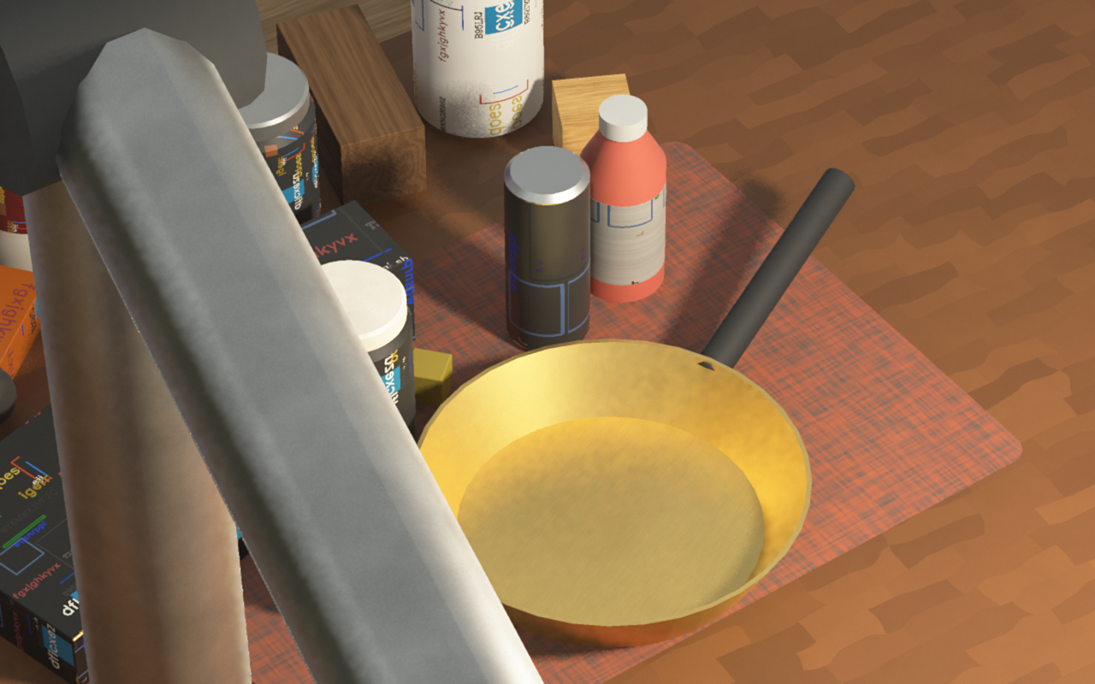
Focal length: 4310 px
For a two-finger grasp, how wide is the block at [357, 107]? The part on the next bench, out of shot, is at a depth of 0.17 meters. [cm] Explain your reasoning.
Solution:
Depth ≈ 281.1 cm
Opposite edges: (315, 119), (402, 87)
Size in the image = √((402 − 315)² + (119 − 87)²) = 93 px
Actual size = depth × size in the image / focal length = 281.1 × 93 / 4310 = 6.1 cm
